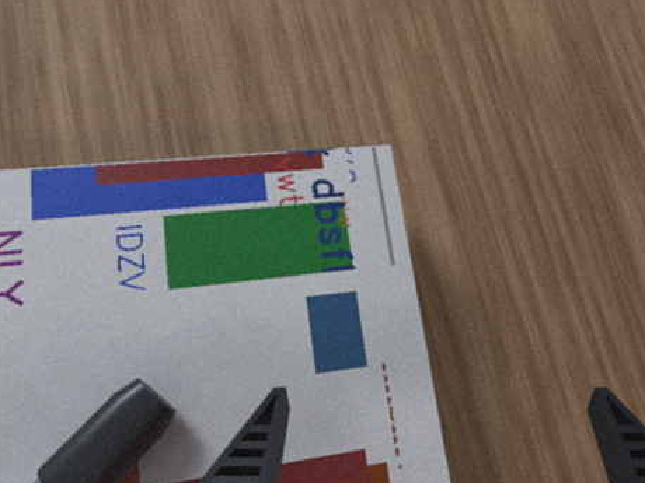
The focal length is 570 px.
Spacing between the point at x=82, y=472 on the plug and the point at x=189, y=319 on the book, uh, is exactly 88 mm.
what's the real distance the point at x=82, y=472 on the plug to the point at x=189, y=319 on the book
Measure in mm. 88 mm
